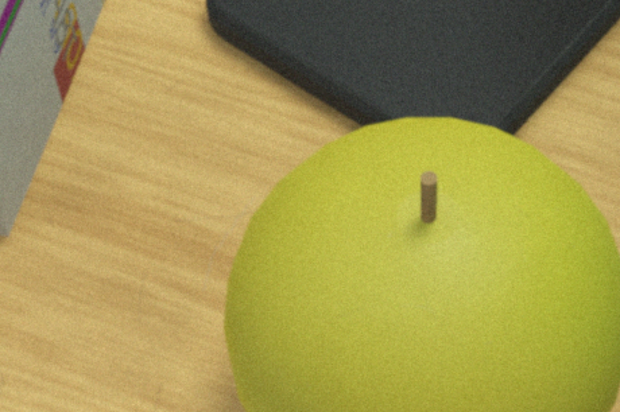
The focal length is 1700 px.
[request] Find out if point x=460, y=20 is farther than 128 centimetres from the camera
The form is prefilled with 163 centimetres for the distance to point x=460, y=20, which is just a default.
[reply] No.
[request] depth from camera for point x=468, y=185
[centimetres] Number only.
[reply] 25.9
